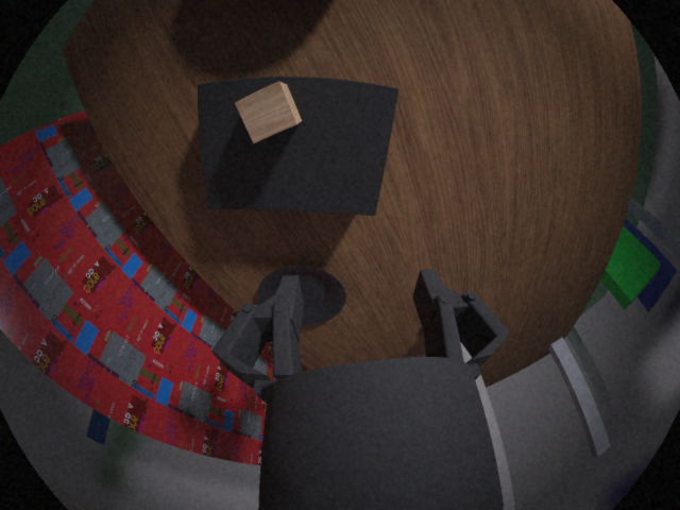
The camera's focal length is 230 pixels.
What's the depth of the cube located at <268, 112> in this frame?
0.145 m.
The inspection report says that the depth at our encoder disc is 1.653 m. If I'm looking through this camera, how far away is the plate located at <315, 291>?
0.394 m.
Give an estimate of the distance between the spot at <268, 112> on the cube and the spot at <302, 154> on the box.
0.062 m.
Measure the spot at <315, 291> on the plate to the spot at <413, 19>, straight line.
0.425 m.
